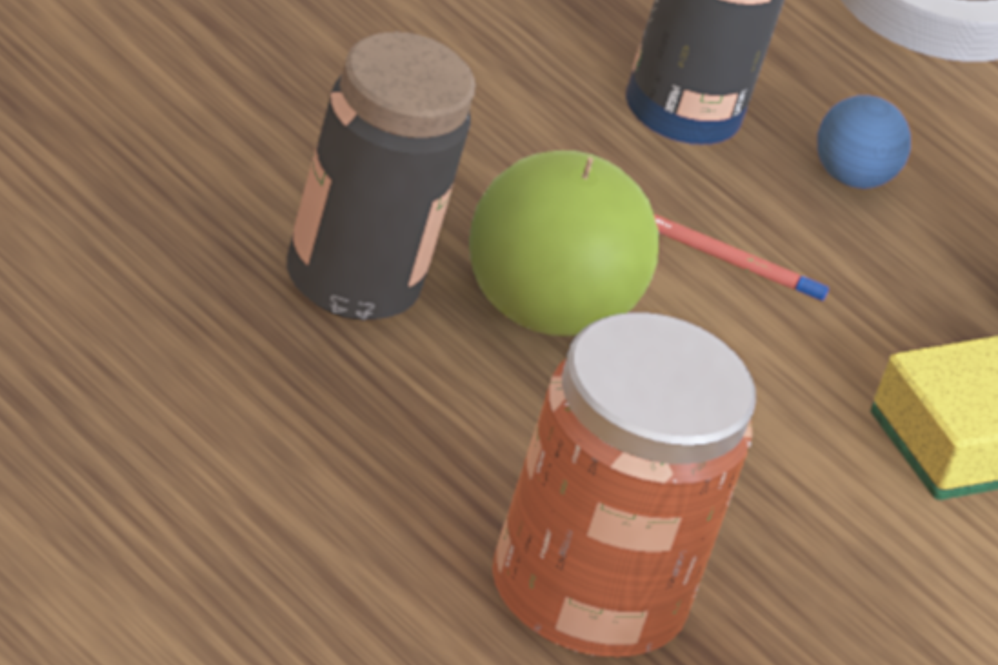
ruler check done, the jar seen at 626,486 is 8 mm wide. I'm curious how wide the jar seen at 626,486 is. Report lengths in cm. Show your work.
8 mm can't be right, so I'll go by the picture.
Distance ≈ 203.2 cm
Edges: (527, 452), (722, 517)
Size in the image = √((722 - 527)² + (517 - 452)²) = 206 px
Focal length ≈ 5080 px
Real size = distance × size in the image / focal length = 203.2 × 206 / 5080 = 8.2 cm
